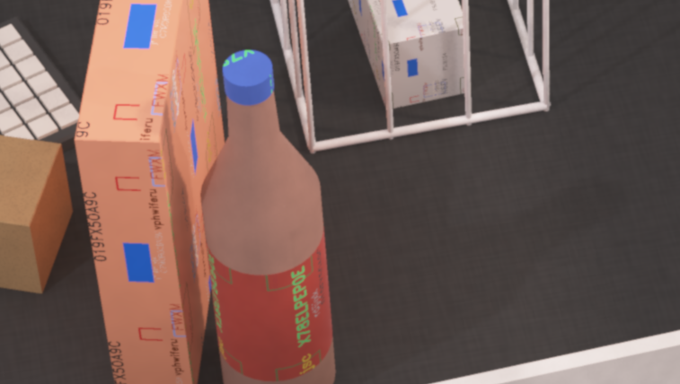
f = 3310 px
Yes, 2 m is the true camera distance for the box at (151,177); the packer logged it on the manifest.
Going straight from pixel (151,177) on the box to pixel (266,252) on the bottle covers 0.09 m.
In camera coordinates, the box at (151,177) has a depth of 2 m.
